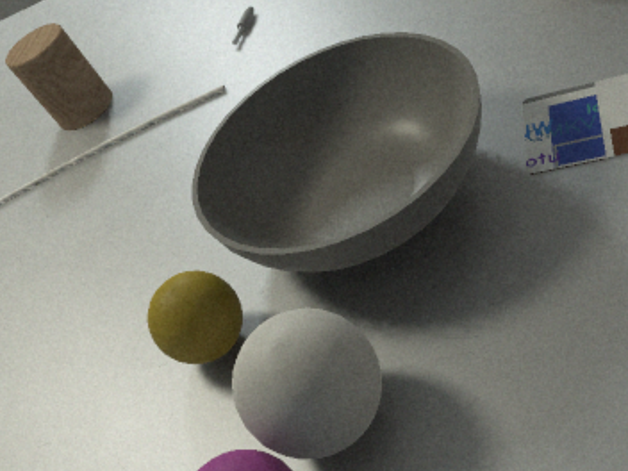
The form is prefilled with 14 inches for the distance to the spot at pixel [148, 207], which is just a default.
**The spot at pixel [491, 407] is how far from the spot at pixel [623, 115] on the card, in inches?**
6.2

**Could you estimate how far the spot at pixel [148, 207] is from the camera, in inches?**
18.1

